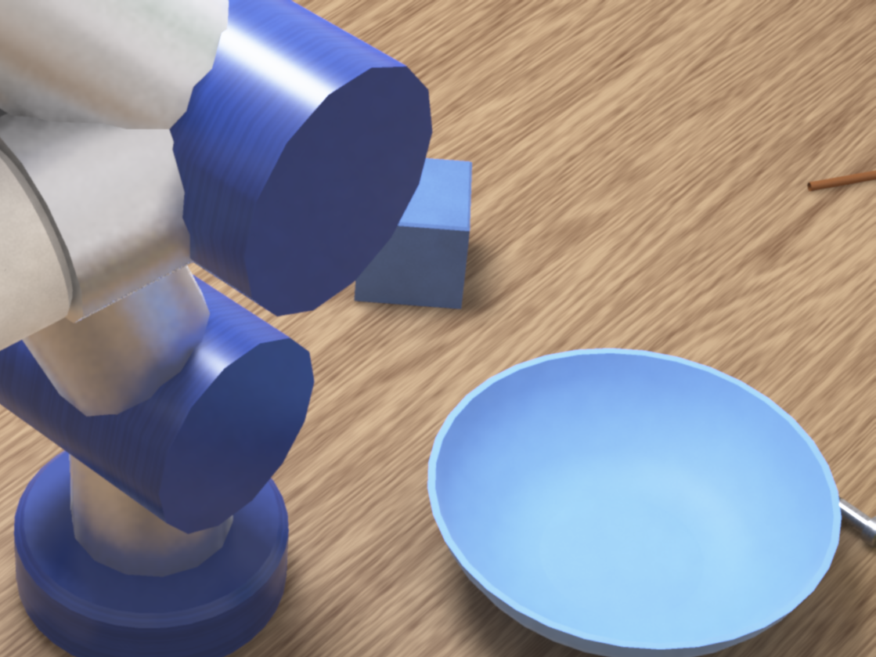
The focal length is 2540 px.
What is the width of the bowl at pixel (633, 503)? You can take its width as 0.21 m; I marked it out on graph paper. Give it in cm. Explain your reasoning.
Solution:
Real size ≈ 21.0 cm (from the question)
So the width is 21.0 cm.
